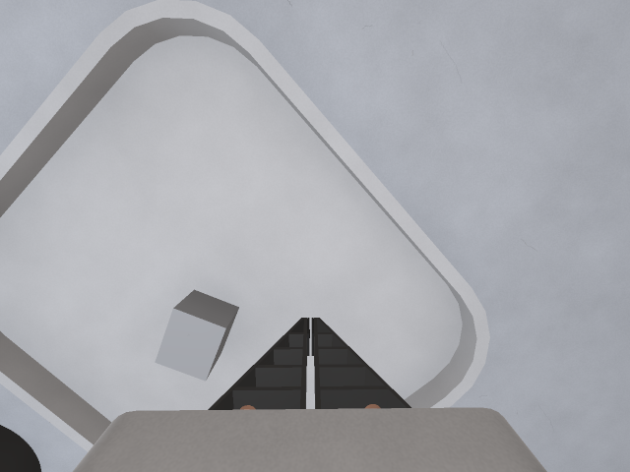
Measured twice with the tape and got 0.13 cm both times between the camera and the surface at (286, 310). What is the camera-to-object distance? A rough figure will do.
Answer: I think there's been a mix-up: it looks like 16 cm, not 0.13 cm.
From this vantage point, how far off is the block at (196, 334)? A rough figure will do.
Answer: 14 cm
